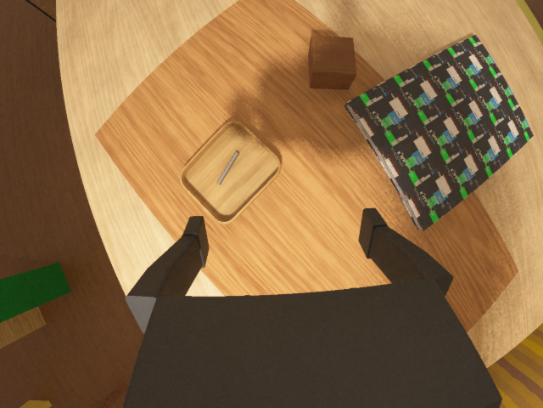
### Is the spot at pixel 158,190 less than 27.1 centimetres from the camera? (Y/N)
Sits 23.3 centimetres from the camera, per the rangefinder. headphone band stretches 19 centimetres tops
Y

